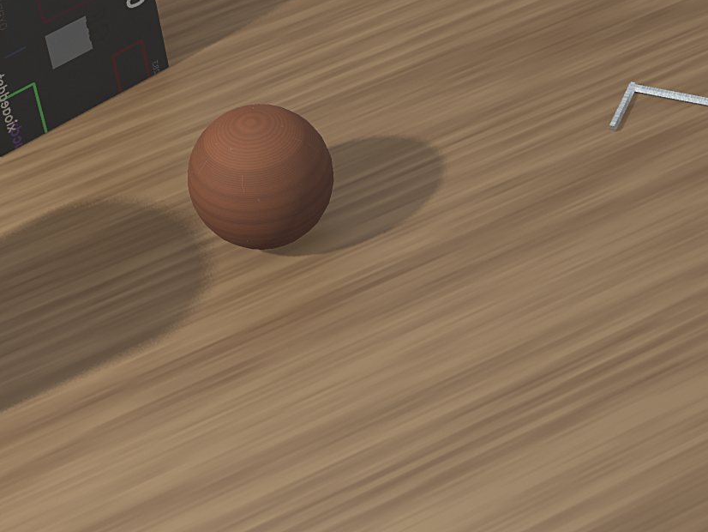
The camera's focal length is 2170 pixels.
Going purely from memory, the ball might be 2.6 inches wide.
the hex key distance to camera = 35.9 inches.
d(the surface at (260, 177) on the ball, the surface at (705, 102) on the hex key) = 7.9 inches.
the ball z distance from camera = 32.3 inches.
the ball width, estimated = 2.2 inches.
